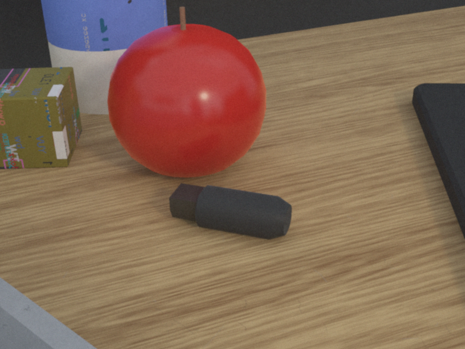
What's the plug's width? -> The plug has a width of 1.9 cm.
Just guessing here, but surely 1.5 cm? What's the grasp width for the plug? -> The plug has a width of 1.9 cm.
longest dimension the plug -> The span of the plug along its longest direction is 5.4 cm.
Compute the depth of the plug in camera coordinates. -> The plug has a depth from the camera of 27.4 cm.
